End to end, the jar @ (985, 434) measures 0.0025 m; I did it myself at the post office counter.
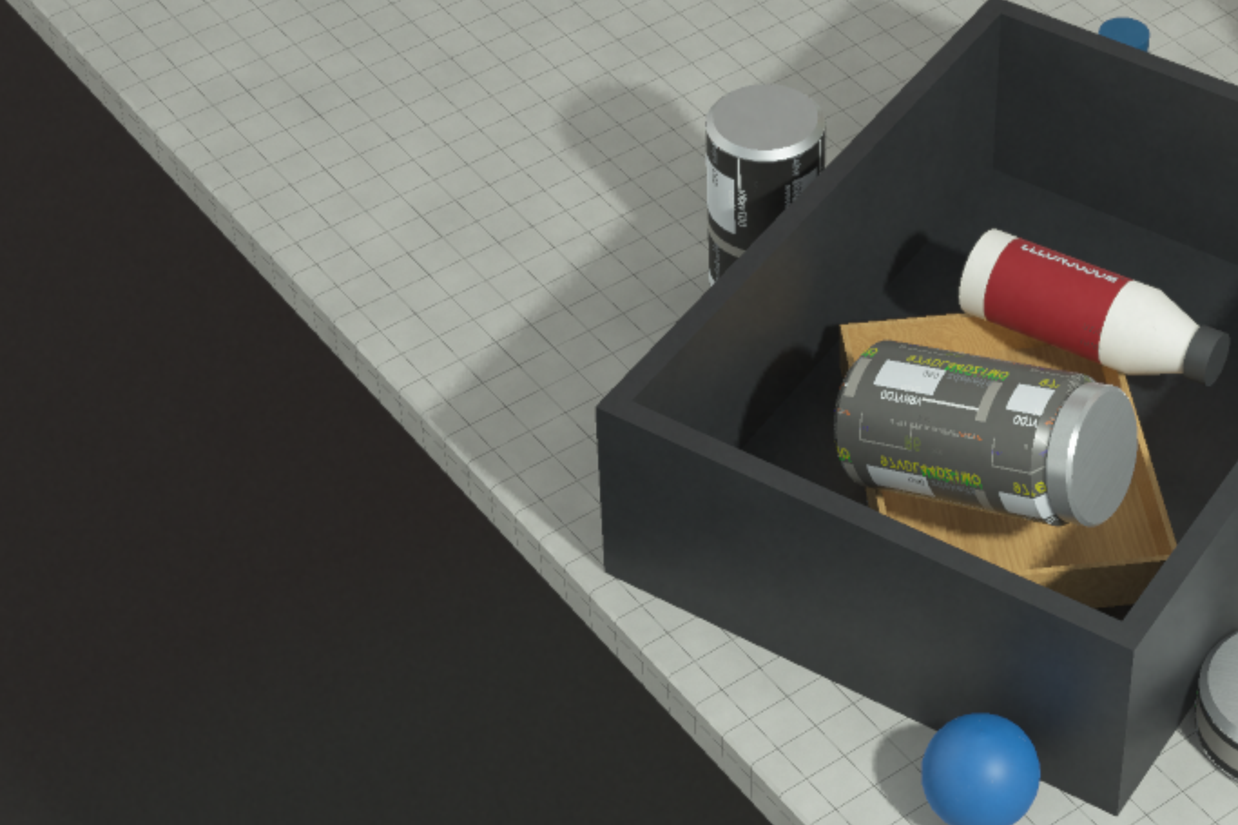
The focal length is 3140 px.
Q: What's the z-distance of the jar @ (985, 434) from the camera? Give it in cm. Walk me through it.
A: 0.0025 m can't be right, so I'll go by the picture.
Real size ~ 15.2 cm
Edges: (836, 403), (1132, 462)
Apparent size = sqrt((1132 - 836)**2 + (462 - 403)**2) = 302 px
Distance from the camera = focal length * real size / apparent size = 3140 * 15.2 / 302 = 158.0 cm
